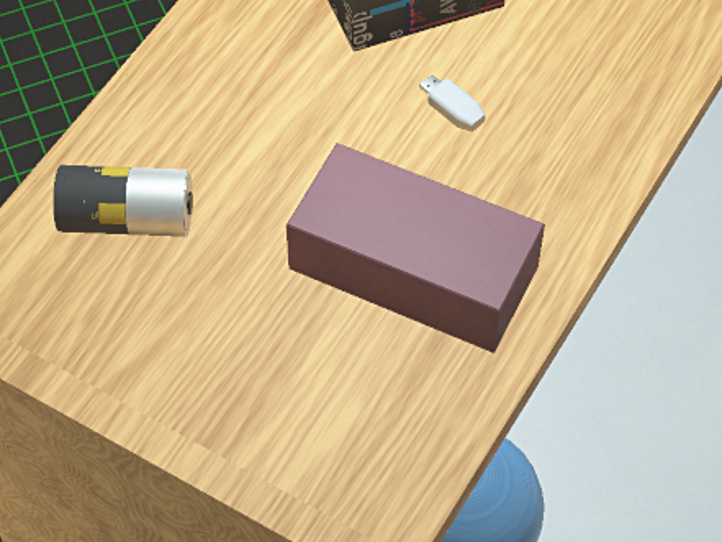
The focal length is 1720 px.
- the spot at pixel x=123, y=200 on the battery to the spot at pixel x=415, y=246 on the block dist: 11.3cm
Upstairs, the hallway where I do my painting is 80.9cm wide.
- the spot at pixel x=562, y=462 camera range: 72.5cm
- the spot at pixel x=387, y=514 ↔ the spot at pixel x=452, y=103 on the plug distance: 18cm
